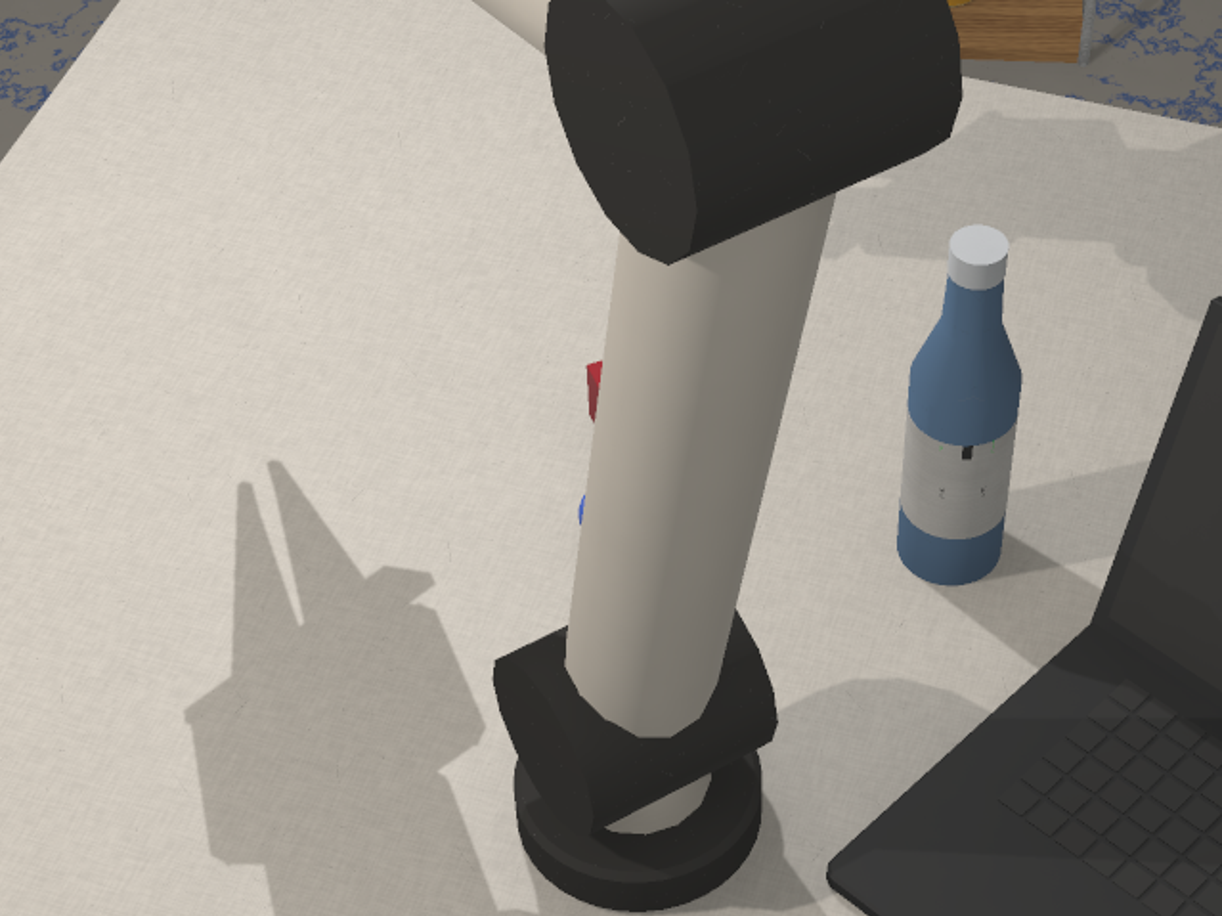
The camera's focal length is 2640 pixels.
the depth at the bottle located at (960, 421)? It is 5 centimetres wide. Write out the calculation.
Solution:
Real size = 5.0 cm (given)
Edge pixels: (909, 398), (1017, 411)
Size in pixels = √((1017 - 909)² + (411 - 398)²) = 109 px
Distance from the camera = focal length · real size / size in pixels = 2640 · 5.0 / 109 = 121.1 cm
